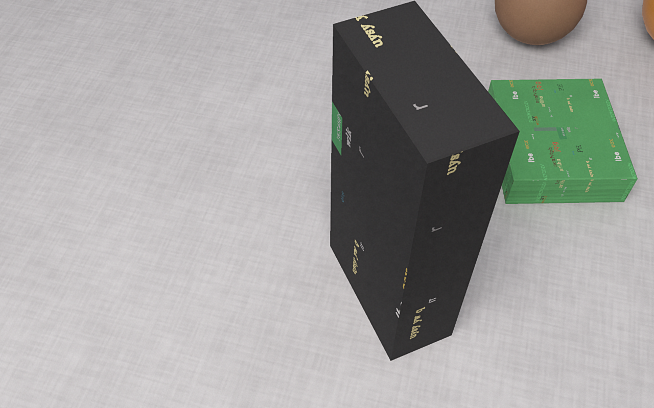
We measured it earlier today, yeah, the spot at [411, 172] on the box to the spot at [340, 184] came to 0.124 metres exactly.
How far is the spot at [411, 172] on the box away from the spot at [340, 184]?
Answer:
It's 0.124 metres, as stated.
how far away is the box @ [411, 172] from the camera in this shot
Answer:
The camera is 0.328 metres from the box @ [411, 172].
